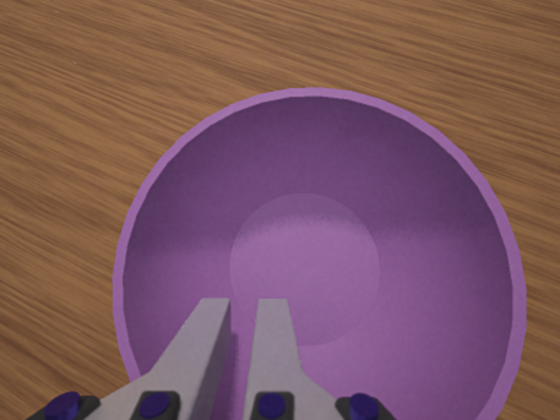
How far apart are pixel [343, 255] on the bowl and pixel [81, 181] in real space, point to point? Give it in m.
0.121 m
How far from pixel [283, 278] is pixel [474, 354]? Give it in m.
0.059 m
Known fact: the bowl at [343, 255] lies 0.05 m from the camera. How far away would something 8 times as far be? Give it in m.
0.4 m
